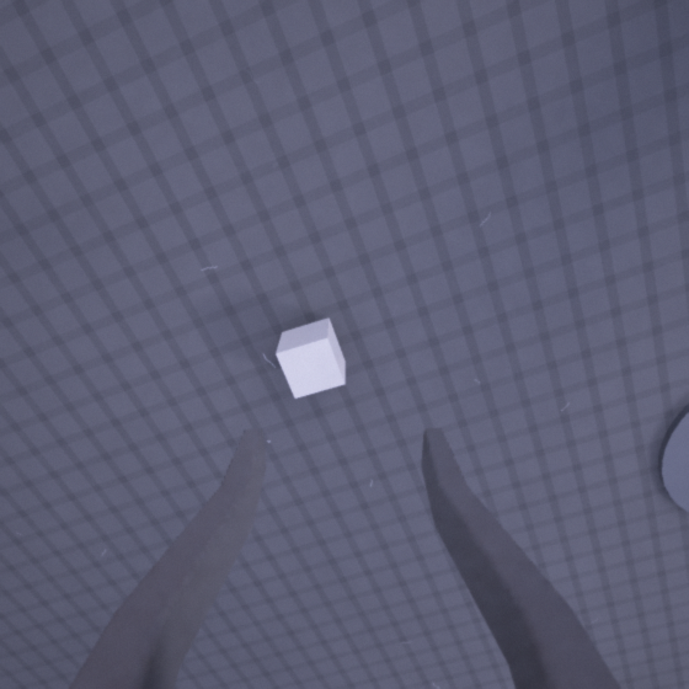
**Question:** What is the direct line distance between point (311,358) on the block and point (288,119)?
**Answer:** Just about 101 mm.

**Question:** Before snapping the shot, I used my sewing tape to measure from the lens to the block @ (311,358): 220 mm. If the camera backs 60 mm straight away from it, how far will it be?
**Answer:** It works out to 280 mm.

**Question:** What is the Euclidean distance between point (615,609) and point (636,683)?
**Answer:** It comes to 87 mm.

